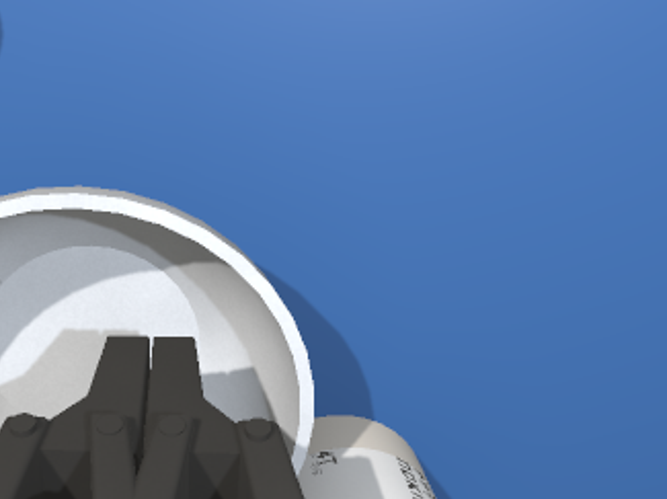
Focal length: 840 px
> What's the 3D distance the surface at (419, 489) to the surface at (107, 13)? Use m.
about 0.133 m
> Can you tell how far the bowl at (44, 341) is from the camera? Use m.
about 0.2 m
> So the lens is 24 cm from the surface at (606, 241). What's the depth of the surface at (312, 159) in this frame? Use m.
about 0.216 m
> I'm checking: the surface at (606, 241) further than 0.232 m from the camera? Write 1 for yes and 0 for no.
1
